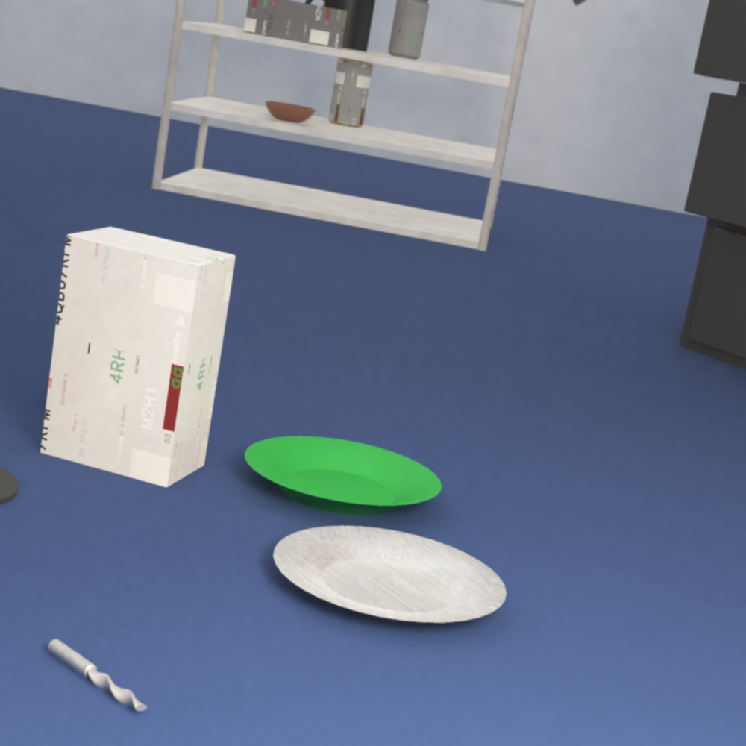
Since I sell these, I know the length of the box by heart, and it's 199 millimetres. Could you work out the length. 199 millimetres
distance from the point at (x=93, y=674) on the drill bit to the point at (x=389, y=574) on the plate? 291 millimetres
